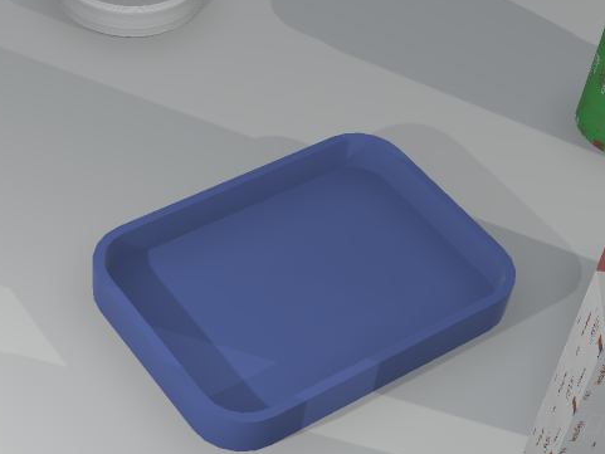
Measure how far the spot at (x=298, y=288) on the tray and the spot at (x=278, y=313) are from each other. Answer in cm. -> 3.1cm
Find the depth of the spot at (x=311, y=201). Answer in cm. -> 114.8cm
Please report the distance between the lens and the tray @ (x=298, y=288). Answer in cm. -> 108cm
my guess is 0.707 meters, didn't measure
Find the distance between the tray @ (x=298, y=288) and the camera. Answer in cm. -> 108cm
